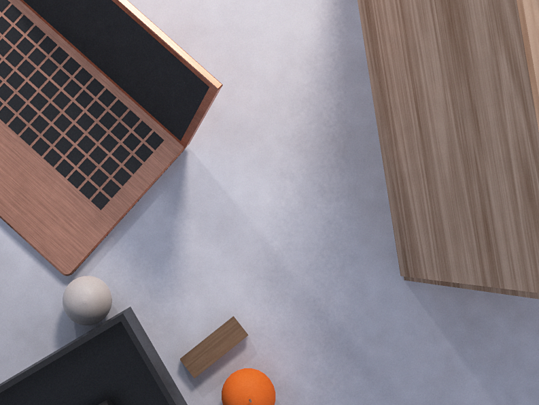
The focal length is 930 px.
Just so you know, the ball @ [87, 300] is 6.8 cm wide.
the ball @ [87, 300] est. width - 6.8 cm
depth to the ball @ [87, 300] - 128.9 cm
